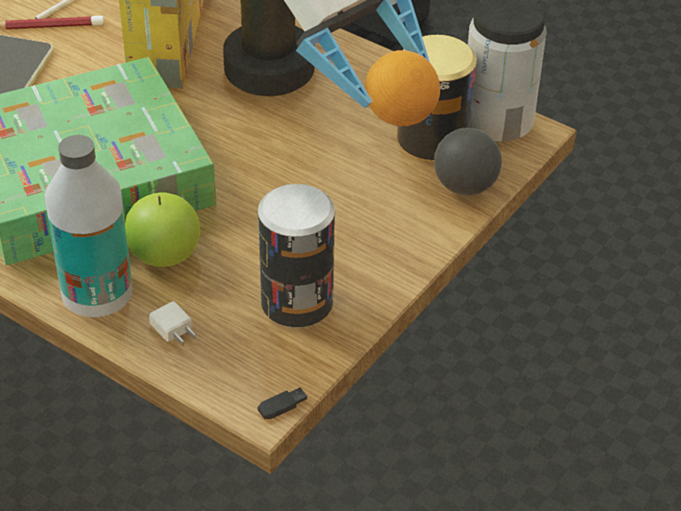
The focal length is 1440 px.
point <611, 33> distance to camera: 3.1m
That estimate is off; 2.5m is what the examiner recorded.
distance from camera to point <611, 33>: 2.5m
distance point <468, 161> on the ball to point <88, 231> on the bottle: 0.3m
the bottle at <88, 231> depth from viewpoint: 1m
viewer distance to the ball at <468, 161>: 1.1m
